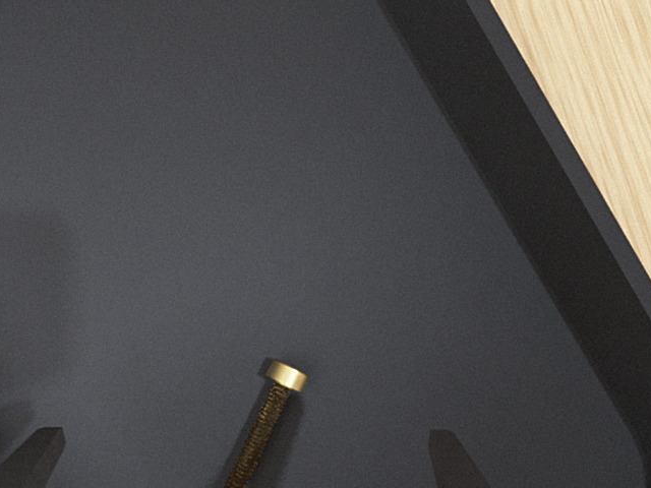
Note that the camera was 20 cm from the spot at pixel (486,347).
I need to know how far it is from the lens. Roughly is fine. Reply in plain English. That's 20 cm.
